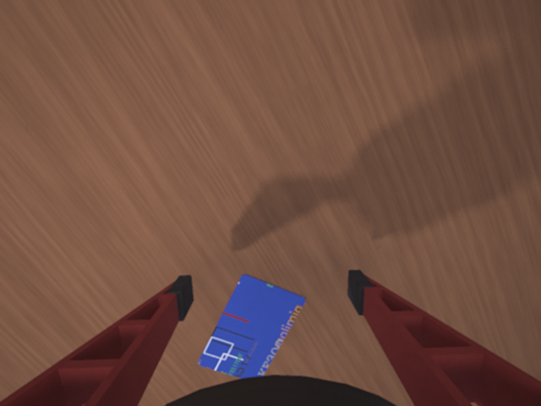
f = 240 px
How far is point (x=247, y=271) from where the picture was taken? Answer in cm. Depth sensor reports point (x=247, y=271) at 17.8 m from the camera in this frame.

17.8 m can't be right. It looks like about 17.8 cm.

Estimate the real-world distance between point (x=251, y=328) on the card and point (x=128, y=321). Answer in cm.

about 11.3 cm

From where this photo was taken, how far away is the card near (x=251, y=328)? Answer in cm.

about 18.8 cm

